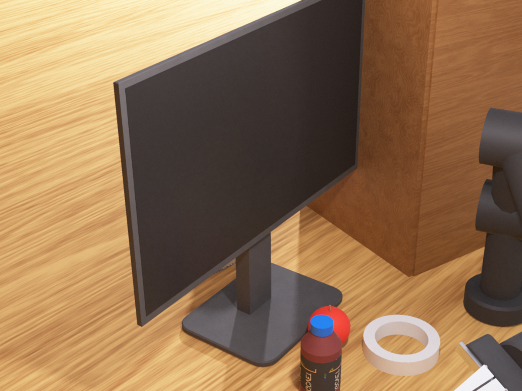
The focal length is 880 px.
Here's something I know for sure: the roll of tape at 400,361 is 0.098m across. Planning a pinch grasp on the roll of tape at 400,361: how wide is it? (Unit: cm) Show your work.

Physical span ≈ 9.8 cm, as given
So the width is 9.8 cm.
